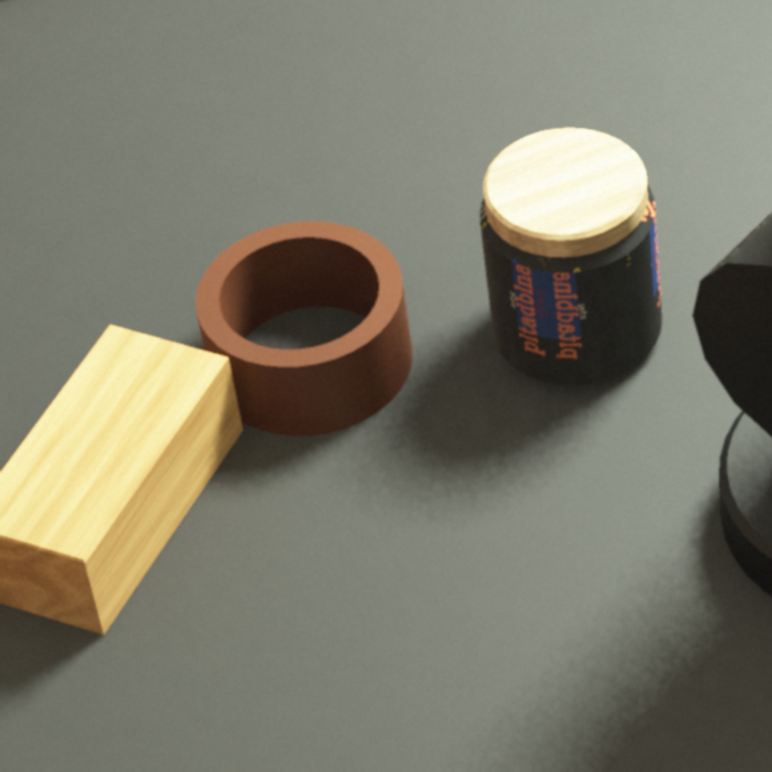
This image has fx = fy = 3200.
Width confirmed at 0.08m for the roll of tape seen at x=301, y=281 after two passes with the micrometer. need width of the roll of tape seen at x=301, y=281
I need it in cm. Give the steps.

Physical span ~ 8.0 cm, as given
So the width is 8.0 cm.
